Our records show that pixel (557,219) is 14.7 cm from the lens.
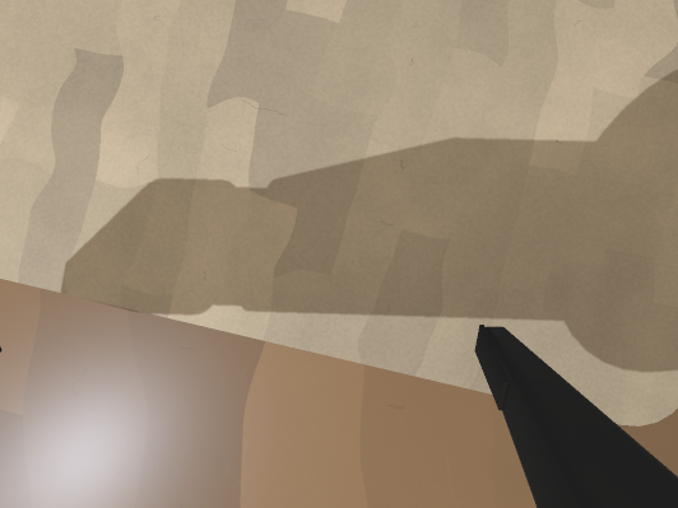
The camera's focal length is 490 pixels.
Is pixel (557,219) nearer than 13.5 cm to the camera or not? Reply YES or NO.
NO

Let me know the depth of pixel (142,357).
approximately 15.1 cm

